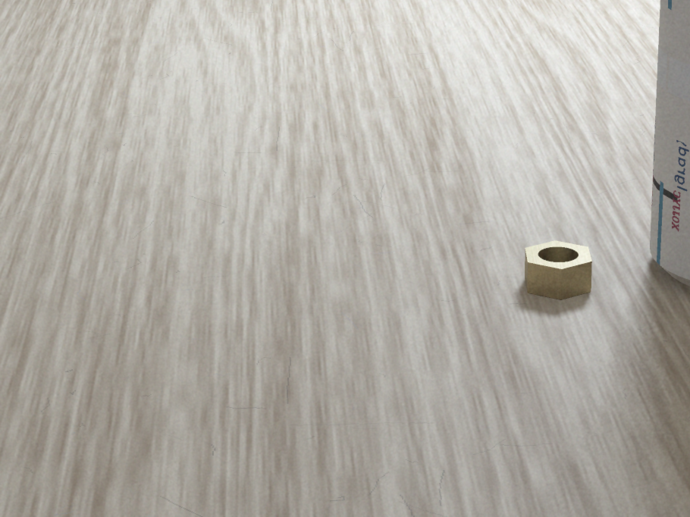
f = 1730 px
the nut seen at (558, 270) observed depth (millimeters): 681
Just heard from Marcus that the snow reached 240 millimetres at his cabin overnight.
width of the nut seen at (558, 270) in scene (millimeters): 26
